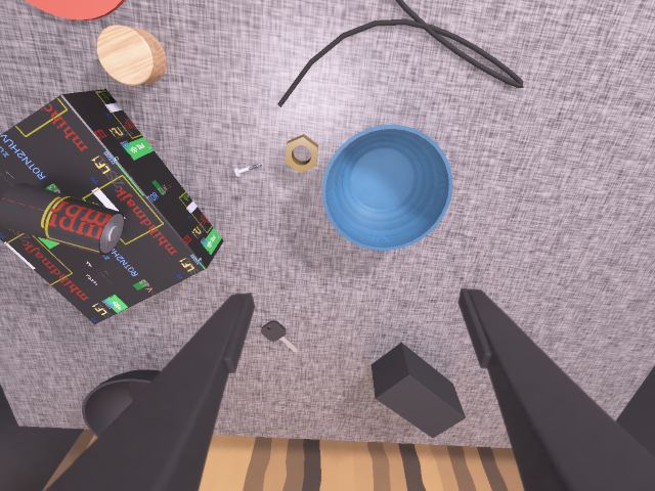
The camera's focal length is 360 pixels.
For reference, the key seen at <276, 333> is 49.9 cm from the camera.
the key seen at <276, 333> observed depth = 49.9 cm
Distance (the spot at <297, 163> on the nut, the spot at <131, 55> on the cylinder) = 16.9 cm
